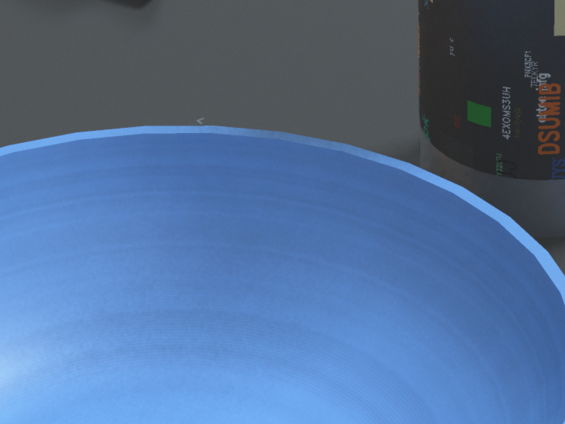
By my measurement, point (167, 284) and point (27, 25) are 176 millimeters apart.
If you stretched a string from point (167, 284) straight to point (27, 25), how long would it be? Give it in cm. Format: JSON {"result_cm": 17.6}
